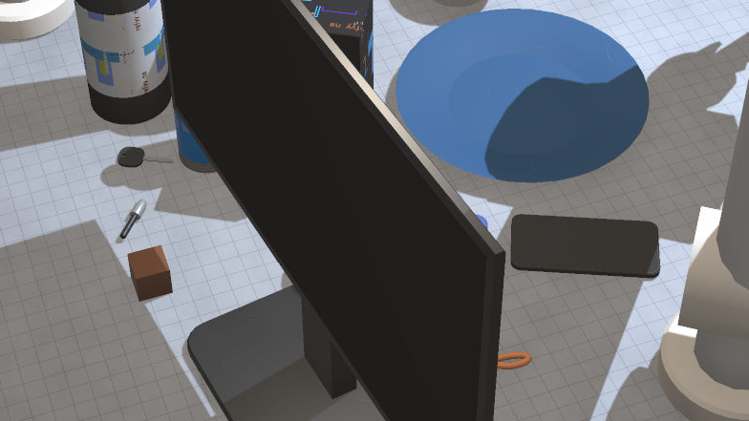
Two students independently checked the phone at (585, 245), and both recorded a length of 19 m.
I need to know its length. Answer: About 0.14 m, going by the photo. Is 19 m a typo?
